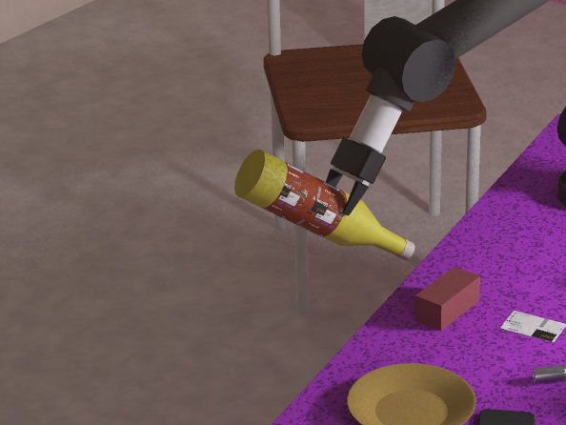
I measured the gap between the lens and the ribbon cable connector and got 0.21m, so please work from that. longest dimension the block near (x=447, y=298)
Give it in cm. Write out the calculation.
Distance from the camera ~ 257.5 cm
Edge pixels: (417, 321), (478, 275)
Span in the image = sqrt((478 - 417)**2 + (321 - 275)**2) = 76 px
Focal length ~ 1710 px
True span = distance from the camera * span in the image / focal length = 257.5 * 76 / 1710 = 11.4 cm
